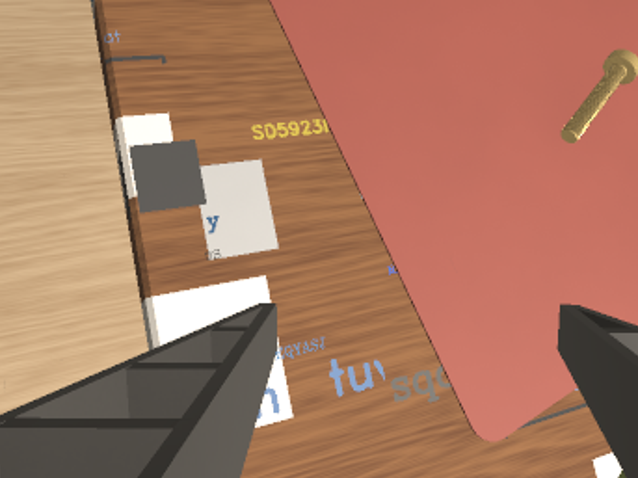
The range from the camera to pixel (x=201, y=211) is 23 cm.
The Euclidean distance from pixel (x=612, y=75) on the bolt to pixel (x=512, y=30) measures 4.8 cm.
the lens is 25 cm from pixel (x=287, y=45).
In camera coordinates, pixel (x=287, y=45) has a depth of 25 cm.
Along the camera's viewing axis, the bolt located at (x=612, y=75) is 28 cm out.
